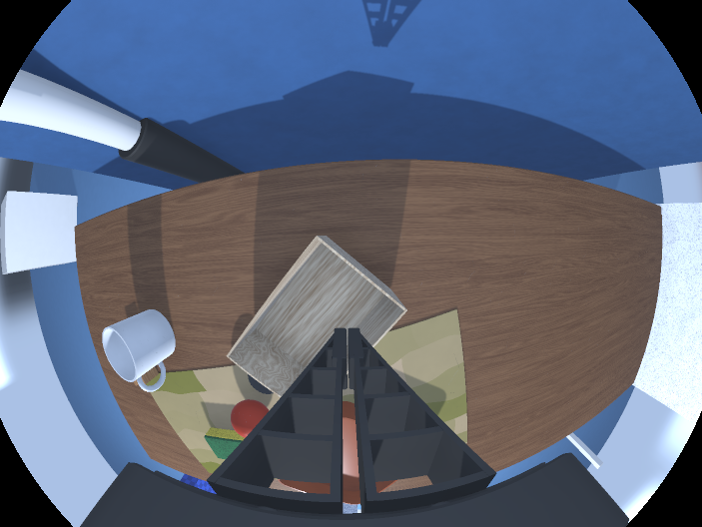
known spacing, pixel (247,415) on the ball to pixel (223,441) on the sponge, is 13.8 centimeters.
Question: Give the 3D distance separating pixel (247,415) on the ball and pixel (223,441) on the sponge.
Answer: It's 13.8 centimeters.

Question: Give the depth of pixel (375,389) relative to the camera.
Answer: 9.5 centimeters.

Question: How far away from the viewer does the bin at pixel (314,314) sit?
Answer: That's 30.4 centimeters.

